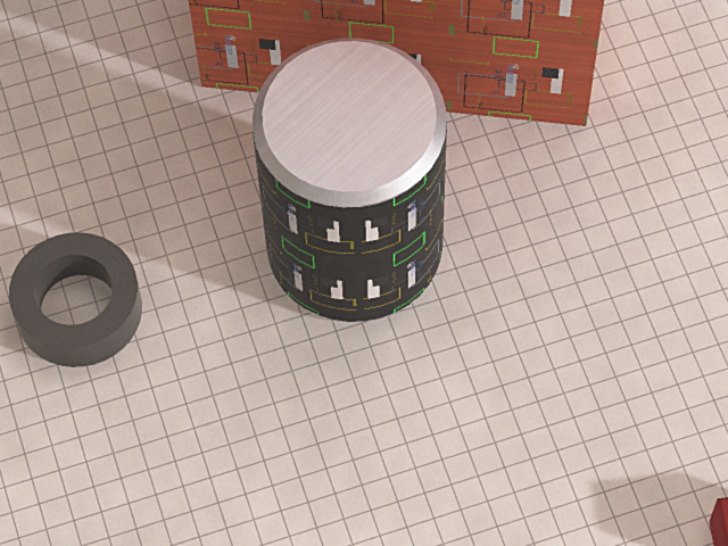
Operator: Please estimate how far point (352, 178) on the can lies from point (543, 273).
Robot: about 5 inches
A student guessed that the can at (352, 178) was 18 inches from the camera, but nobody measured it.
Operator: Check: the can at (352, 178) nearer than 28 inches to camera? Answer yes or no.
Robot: no
